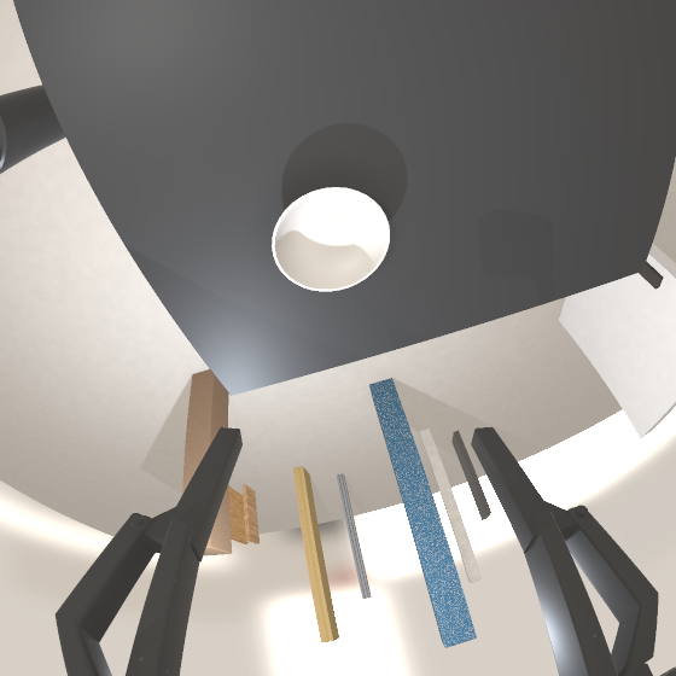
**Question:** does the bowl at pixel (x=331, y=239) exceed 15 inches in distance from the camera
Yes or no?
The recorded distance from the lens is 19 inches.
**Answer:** Yes

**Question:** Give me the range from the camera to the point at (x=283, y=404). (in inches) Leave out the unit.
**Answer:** 109

